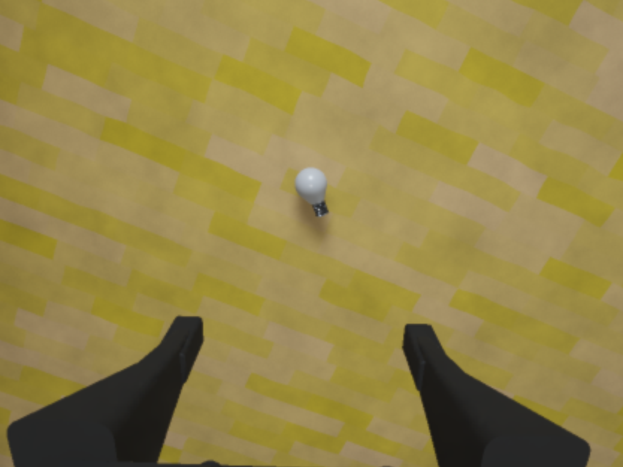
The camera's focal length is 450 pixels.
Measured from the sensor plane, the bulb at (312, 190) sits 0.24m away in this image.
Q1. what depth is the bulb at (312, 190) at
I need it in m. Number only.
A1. 0.24

